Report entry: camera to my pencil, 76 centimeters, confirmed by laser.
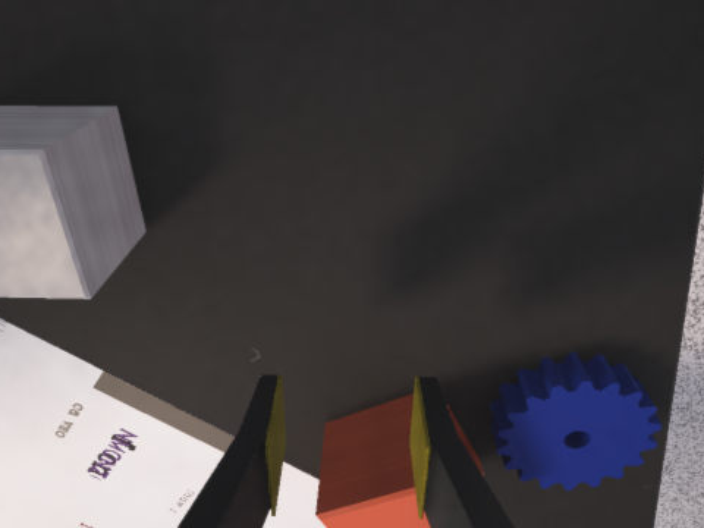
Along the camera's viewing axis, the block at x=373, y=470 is 16 centimeters out.
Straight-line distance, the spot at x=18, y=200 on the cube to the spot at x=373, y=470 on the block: 12 centimeters.
